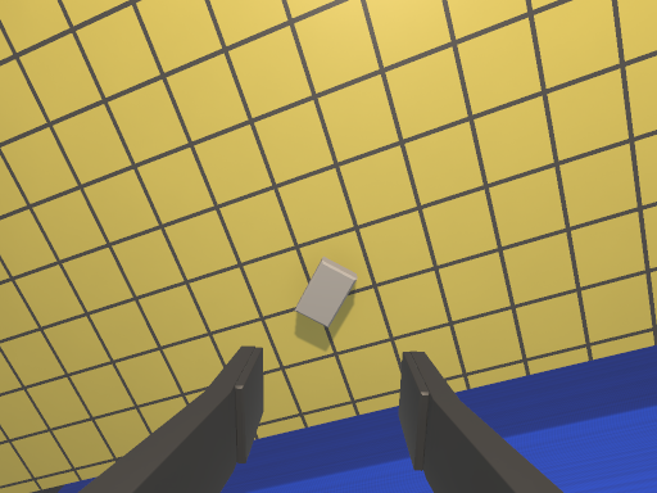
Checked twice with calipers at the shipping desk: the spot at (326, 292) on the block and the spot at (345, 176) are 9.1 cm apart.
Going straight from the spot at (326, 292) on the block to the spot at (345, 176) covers 9.1 cm.
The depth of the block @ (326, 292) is 23.1 cm.
